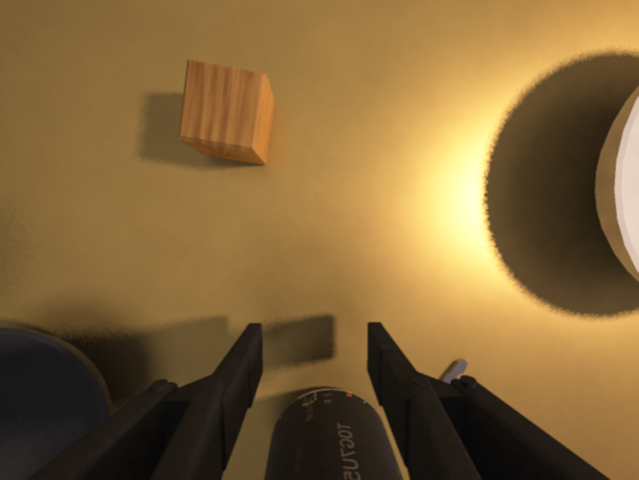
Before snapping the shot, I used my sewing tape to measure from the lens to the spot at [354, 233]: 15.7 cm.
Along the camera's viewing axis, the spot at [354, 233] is 15.7 cm out.
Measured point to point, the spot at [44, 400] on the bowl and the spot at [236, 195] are 15.2 cm apart.
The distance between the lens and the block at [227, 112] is 11.8 cm.
